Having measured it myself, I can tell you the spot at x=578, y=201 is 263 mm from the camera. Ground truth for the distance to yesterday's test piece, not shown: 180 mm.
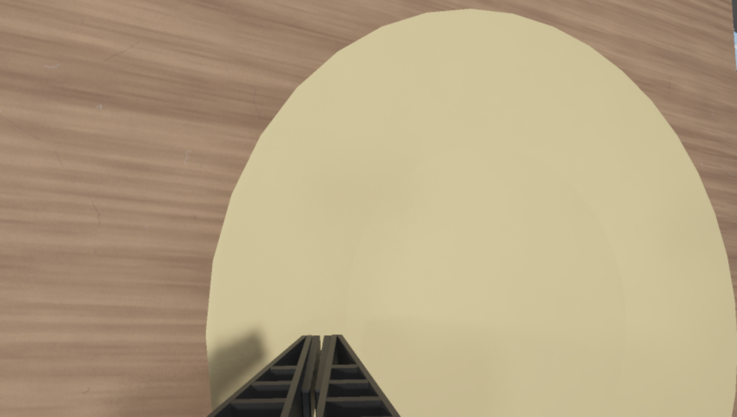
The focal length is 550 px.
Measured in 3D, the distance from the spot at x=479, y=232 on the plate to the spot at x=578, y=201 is 60 mm.
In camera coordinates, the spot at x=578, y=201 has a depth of 263 mm.
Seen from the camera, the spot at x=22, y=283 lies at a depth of 169 mm.
